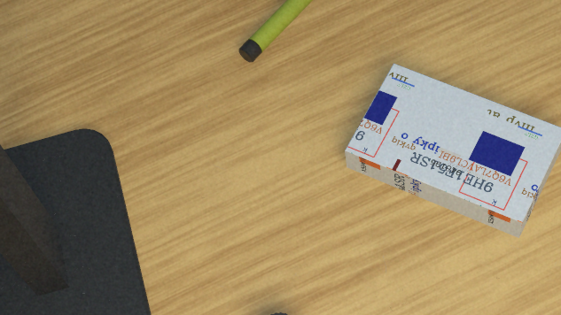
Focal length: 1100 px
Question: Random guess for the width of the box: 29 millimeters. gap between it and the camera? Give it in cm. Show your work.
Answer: Real span ≈ 9.3 cm
Endpoints: (431, 202), (475, 95)
Span in pixels = sqrt((475 - 431)^2 + (202 - 95)^2) = 116 px
Depth = focal length * real span / span in pixels = 1100 * 9.3 / 116 = 88.2 cm
